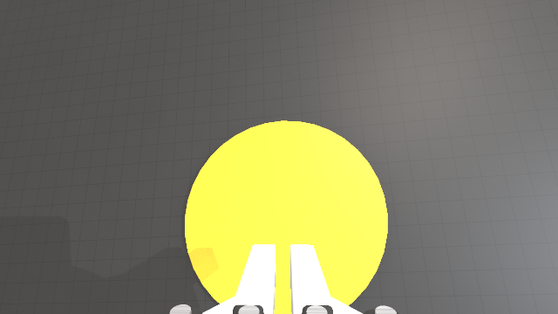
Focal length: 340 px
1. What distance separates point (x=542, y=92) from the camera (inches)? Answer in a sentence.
I'd say 6.9 inches.
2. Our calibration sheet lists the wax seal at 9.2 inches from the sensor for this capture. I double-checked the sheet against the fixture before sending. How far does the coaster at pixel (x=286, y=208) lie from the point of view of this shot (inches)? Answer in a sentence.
I'd say 6.9 inches.
